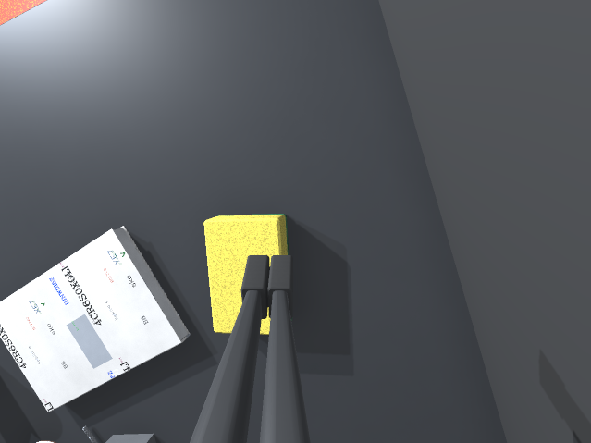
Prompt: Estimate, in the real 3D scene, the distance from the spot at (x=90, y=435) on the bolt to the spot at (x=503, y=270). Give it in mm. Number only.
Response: 497

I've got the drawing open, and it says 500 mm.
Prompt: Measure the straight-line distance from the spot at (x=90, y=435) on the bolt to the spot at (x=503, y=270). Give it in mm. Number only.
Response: 500

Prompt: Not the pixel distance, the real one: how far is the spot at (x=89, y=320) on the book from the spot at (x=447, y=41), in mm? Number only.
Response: 427

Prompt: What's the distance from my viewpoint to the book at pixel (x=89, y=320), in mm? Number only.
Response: 399

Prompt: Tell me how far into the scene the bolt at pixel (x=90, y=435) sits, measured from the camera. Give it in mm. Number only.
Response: 441

